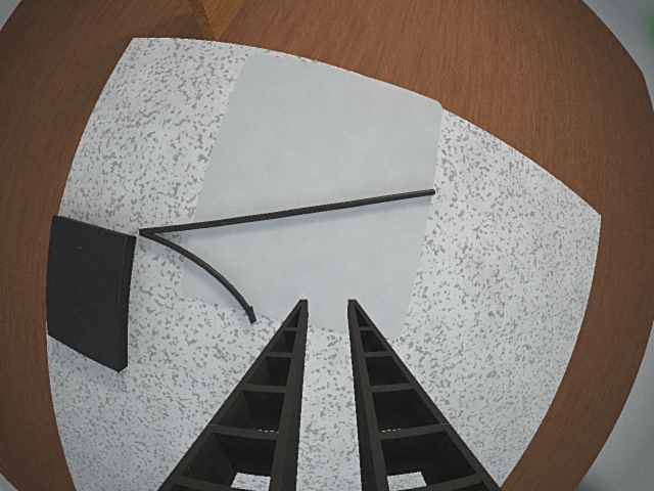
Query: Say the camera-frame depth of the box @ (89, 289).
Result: 233 mm
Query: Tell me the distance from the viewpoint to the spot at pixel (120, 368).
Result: 240 mm
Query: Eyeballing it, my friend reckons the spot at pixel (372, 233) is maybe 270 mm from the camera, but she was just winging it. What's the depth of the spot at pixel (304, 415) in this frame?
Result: 283 mm
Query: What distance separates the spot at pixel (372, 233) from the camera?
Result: 287 mm
